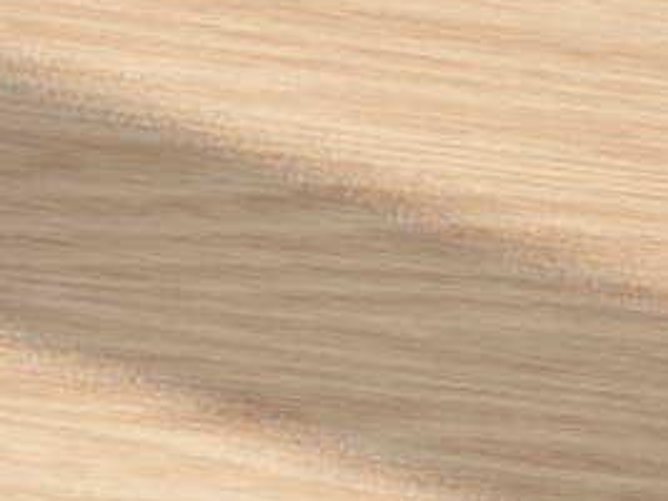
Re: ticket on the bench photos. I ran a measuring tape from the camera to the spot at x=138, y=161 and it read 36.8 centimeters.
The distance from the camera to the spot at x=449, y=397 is 36.7 centimeters.
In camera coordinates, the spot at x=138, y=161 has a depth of 36.8 centimeters.
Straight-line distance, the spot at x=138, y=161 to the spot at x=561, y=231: 14.9 centimeters.
